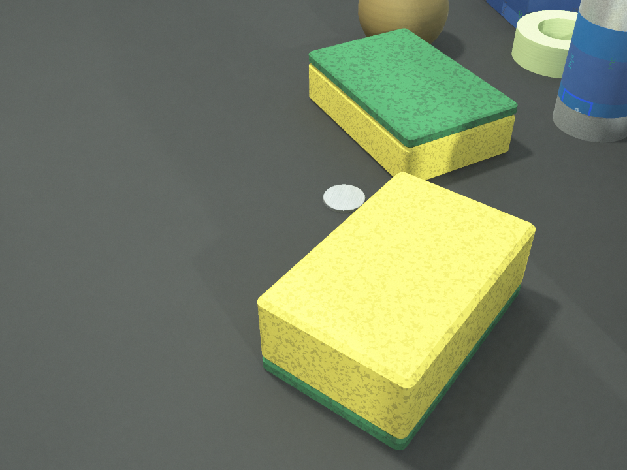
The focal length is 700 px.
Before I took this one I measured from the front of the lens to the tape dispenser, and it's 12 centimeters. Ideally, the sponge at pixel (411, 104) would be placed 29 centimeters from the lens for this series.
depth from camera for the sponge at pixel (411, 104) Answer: 34.8 centimeters
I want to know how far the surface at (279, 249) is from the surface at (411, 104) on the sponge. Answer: 10.3 centimeters
